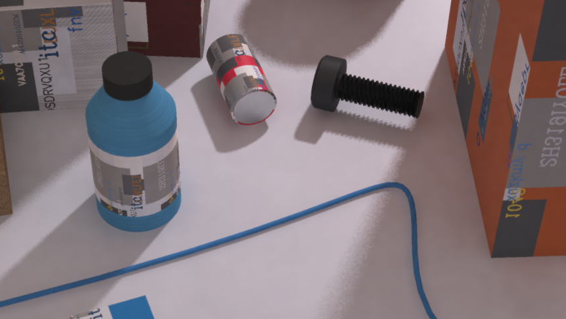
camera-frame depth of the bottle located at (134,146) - 0.784 metres
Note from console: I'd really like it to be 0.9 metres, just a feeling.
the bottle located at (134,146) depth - 0.784 metres
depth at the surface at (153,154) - 0.795 metres
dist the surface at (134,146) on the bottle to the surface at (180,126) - 0.127 metres
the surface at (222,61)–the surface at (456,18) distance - 0.167 metres
